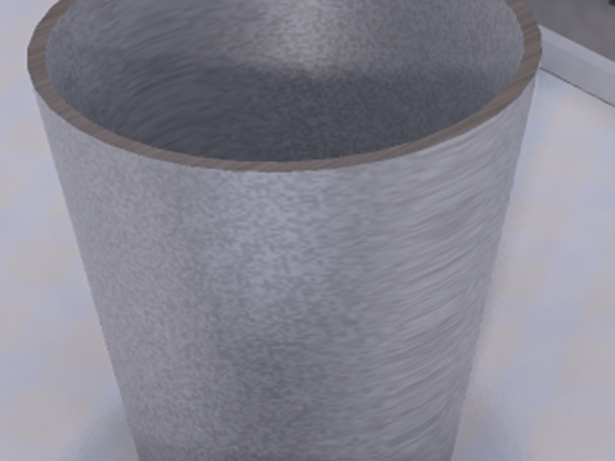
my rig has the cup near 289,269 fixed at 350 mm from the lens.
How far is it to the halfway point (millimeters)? That comes to 175 mm.
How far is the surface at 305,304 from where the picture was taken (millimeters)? Depth: 356 mm.
